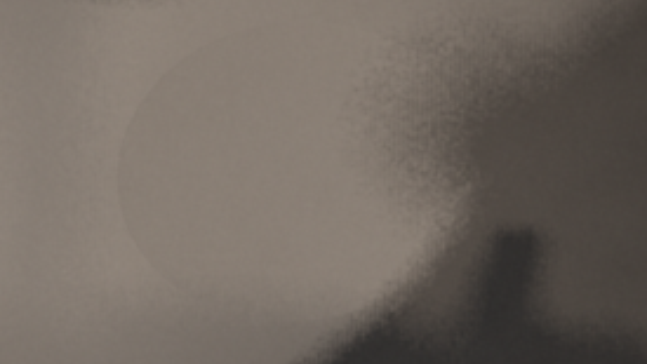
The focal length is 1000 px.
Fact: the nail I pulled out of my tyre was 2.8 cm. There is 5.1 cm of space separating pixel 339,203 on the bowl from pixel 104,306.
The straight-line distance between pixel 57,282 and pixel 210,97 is 4.8 cm.
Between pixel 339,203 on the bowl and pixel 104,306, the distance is 5.1 cm.
